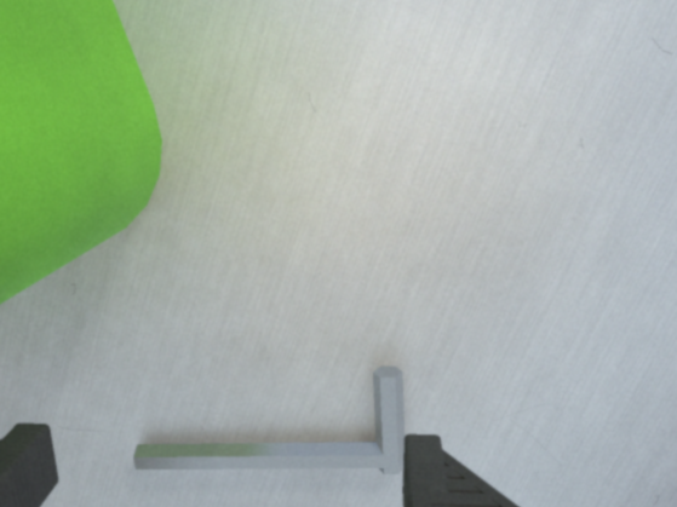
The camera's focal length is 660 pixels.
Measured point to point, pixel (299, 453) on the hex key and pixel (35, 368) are 72 mm apart.
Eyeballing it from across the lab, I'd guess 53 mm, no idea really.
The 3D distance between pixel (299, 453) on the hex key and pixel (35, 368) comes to 72 mm.
